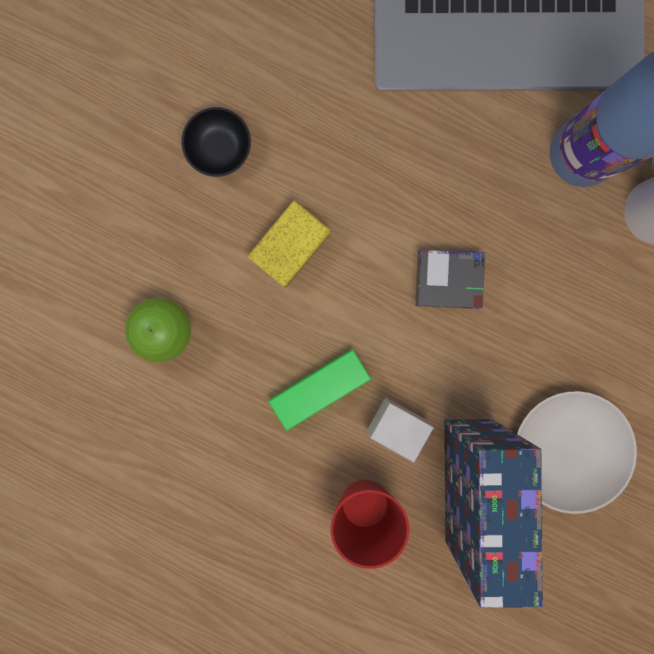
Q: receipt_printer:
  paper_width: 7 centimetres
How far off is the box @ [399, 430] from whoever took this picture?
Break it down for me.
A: True span ≈ 6.9 cm
Edge pixels: (374, 416), (424, 443)
Span in pixels = √((424 - 374)² + (443 - 416)²) = 57 px
Focal length ≈ 690 px
Distance from the camera = focal length × true span / span in pixels = 690 × 6.9 / 57 = 83.5 cm
